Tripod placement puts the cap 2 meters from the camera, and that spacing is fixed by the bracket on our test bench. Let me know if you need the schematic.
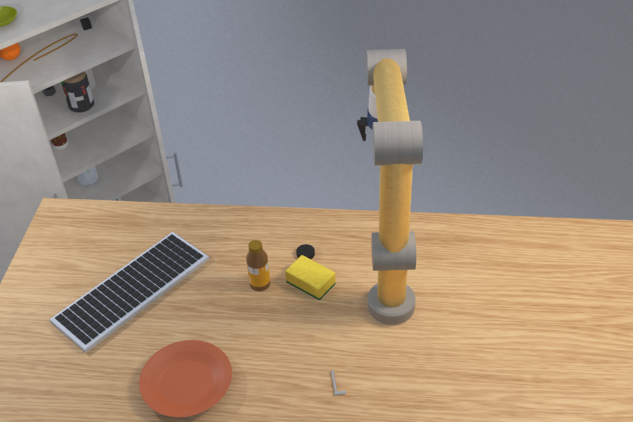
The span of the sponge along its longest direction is 0.1 meters.
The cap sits 2 meters from the camera.
